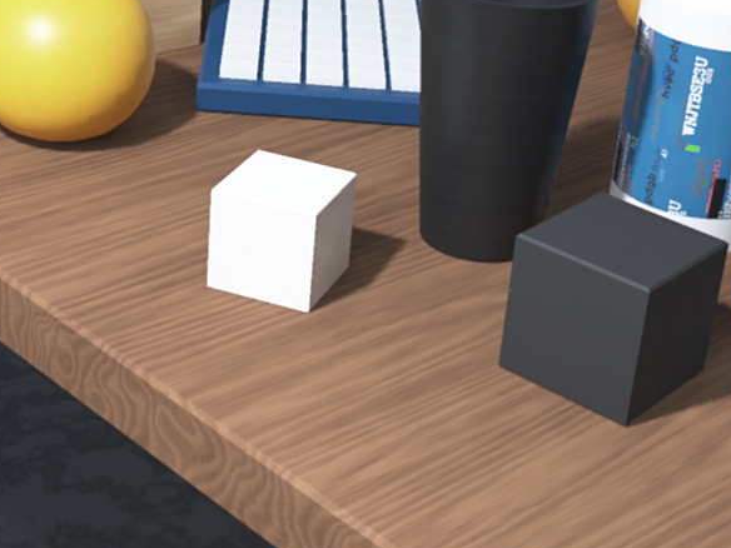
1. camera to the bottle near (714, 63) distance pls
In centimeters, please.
62.5 centimetres.
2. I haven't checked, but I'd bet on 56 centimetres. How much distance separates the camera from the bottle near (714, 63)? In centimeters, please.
Maybe 62.5 centimetres.
